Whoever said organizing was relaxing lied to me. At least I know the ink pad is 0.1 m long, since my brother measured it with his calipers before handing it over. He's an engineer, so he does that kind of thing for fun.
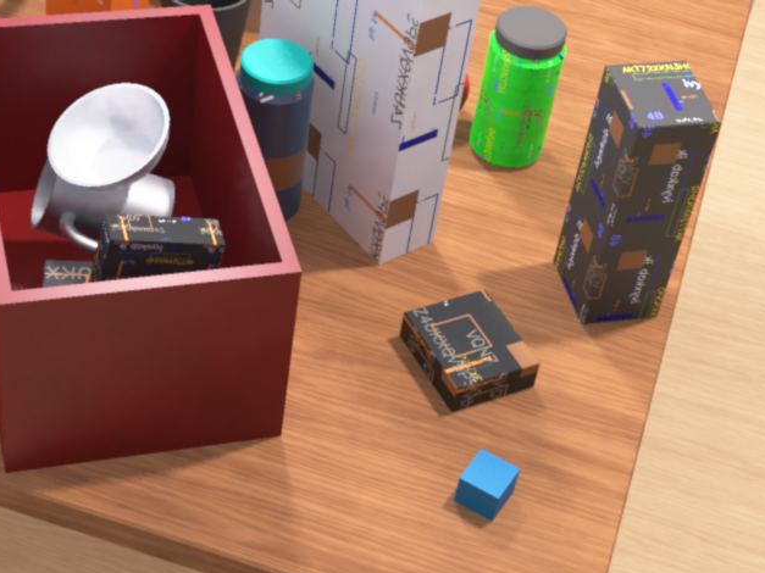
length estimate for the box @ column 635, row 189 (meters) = 0.22
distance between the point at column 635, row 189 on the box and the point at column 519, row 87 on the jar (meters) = 0.2
